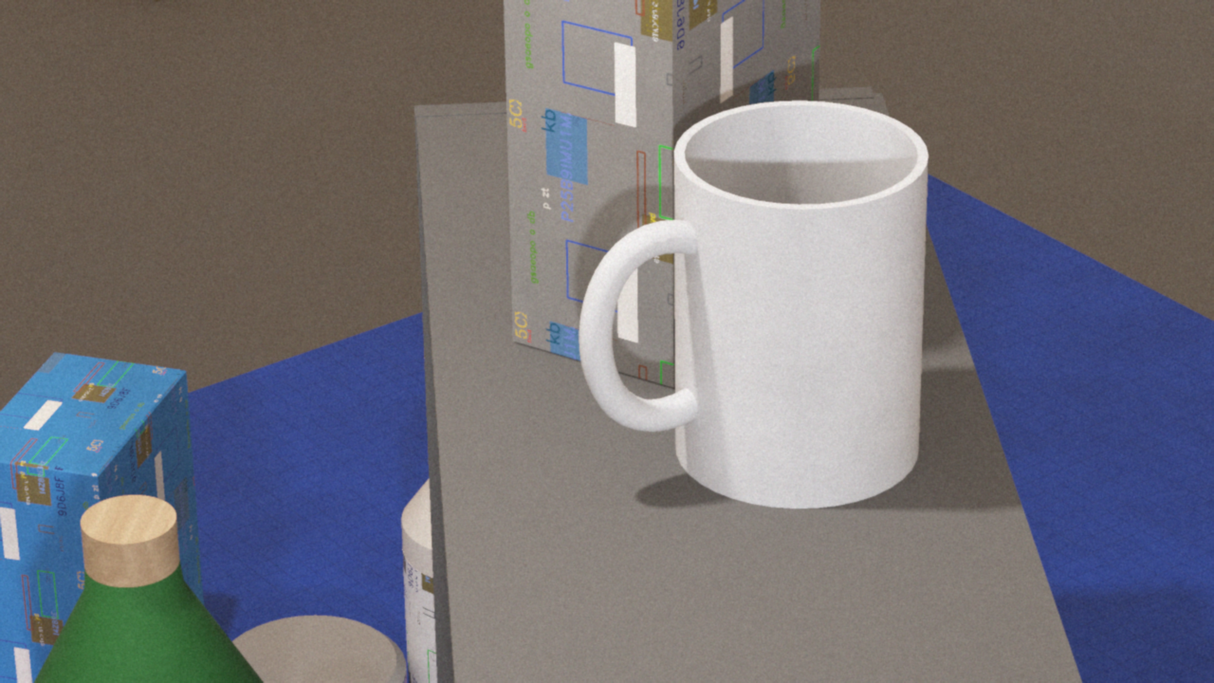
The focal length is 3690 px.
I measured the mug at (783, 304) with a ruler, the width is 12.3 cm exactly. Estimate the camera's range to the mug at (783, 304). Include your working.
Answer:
Physical span ≈ 12.3 cm (your figure)
Edges: (584, 297), (922, 308)
Span in pixels = √((922 − 584)² + (308 − 297)²) = 338 px
Depth = focal length × physical span / span in pixels = 3690 × 12.3 / 338 = 134.3 cm
